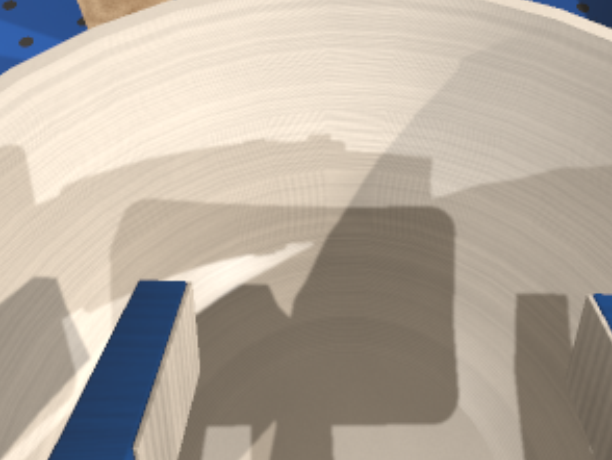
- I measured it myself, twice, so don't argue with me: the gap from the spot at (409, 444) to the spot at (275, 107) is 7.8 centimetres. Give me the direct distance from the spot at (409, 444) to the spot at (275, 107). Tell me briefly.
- 7.8 centimetres
